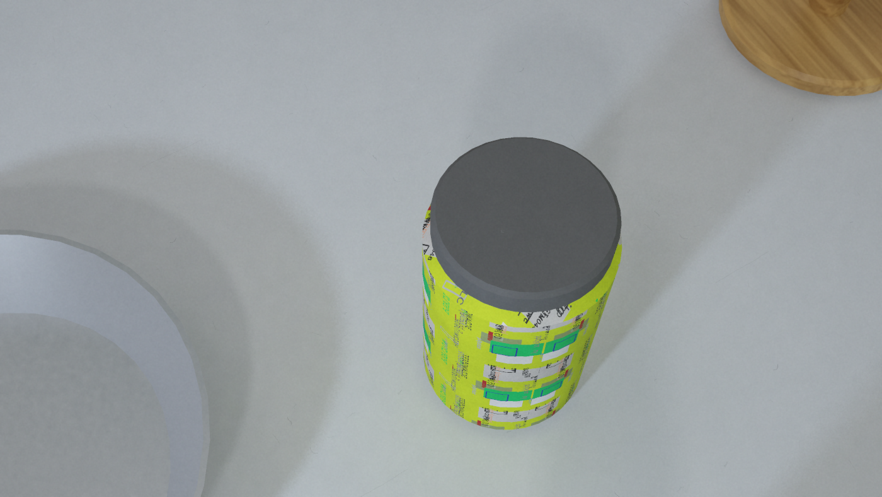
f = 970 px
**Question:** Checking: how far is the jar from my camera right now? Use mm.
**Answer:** 369 millimetres

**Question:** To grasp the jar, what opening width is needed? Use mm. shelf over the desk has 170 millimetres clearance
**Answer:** 78 millimetres

